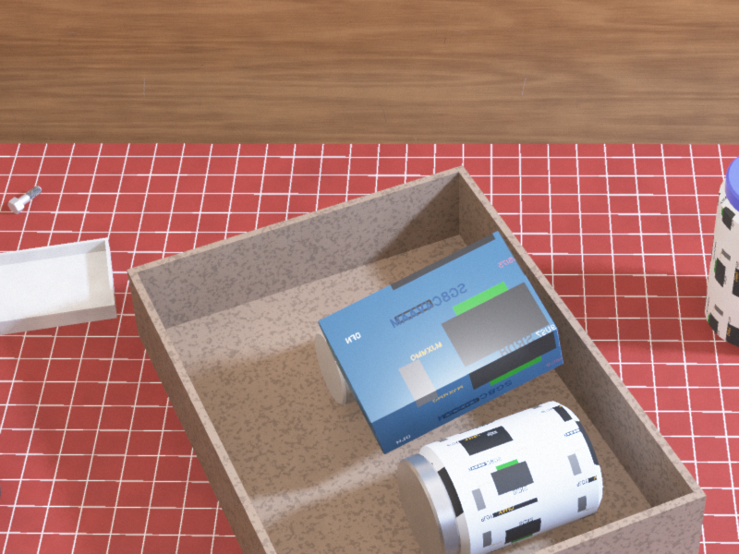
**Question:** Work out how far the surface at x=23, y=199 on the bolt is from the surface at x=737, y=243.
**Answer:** 2.1 ft

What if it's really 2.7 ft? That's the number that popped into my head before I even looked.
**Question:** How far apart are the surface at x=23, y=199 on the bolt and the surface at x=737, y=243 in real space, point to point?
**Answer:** 2.1 ft

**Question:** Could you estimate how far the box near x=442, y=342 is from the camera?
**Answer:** 4.4 ft

